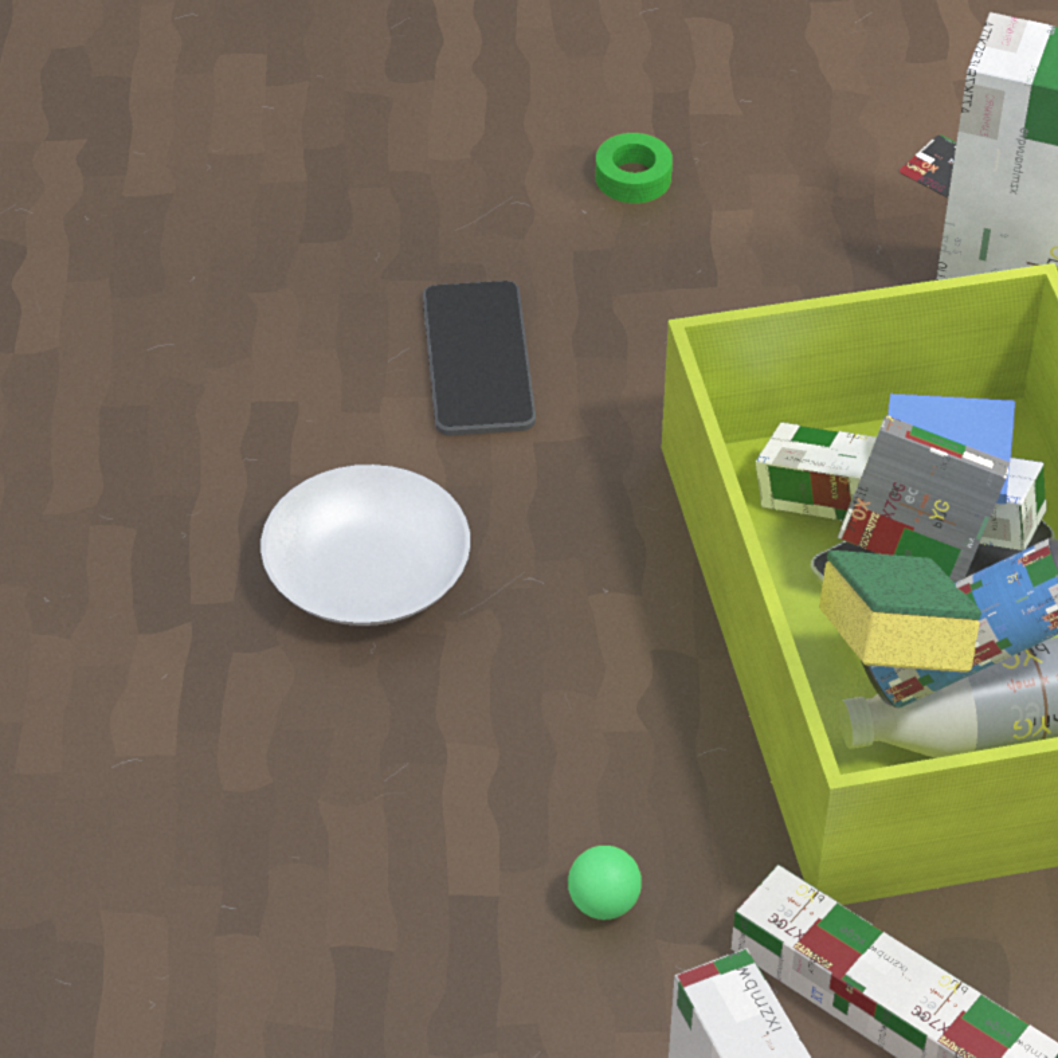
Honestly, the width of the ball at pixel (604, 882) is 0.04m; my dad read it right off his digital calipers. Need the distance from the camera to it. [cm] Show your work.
Real size = 4.0 cm (your figure)
Opposite edges: (568, 882), (641, 882)
Size in the image = 641 - 568 = 73 px
Focal length ~ 2980 px
Distance = focal length * real size / size in the image = 2980 * 4.0 / 73 = 163.3 cm
